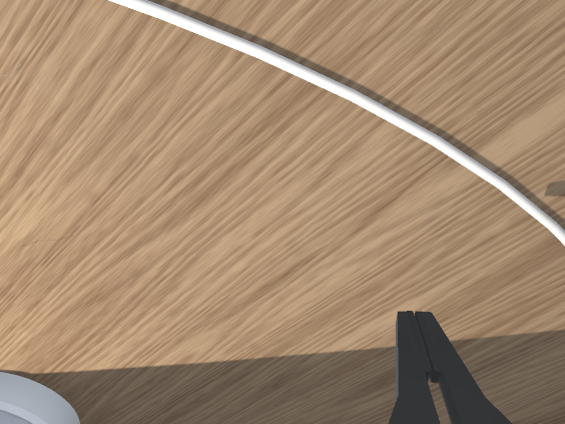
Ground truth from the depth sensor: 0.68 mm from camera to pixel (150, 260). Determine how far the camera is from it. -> That 0.68 mm doesn't fit this picture. I'd estimate 195 mm.
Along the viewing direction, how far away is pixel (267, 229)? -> 180 mm
